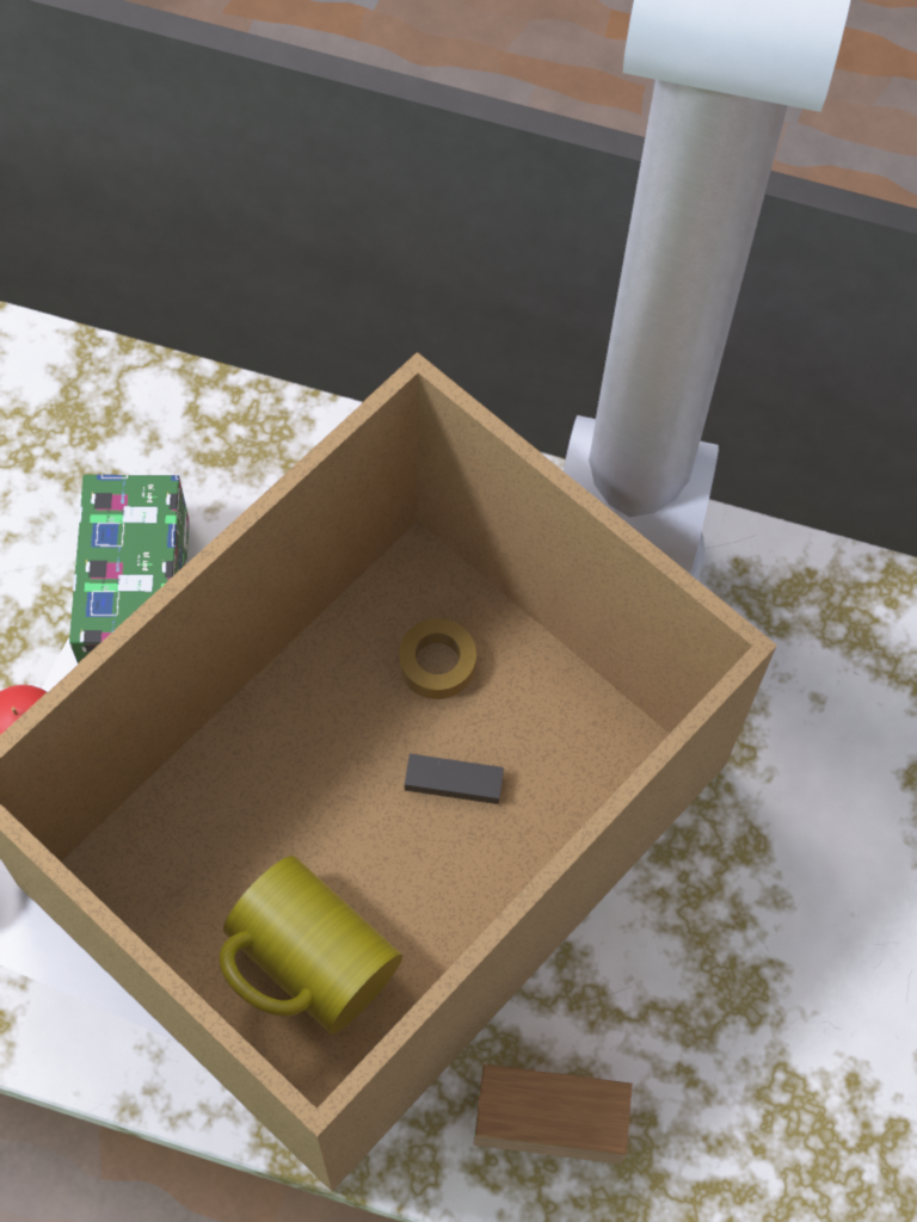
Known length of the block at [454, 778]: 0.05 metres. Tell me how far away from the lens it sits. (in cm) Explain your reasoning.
True size = 5.0 cm (as stated)
Endpoints: (406, 771), (500, 785)
Size in the image = √((500 - 406)² + (785 - 771)²) = 95 px
Focal length ≈ 2030 px
Depth = focal length × true size / size in the image = 2030 × 5.0 / 95 = 106.8 cm
